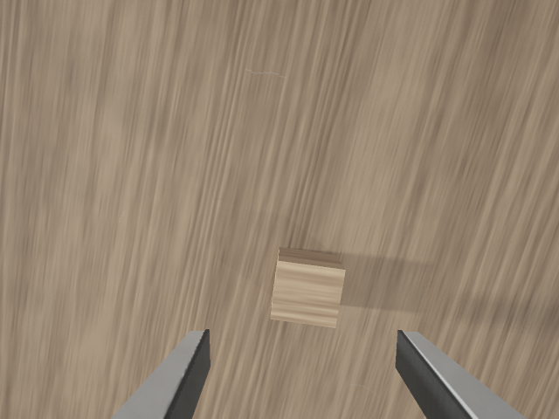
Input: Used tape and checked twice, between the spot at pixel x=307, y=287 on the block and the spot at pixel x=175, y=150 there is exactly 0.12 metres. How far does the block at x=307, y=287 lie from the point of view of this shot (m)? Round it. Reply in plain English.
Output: Depth: 0.15 metres.
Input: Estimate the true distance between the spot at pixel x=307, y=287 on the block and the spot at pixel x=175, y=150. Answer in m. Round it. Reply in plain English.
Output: Straight line: 0.12 metres.
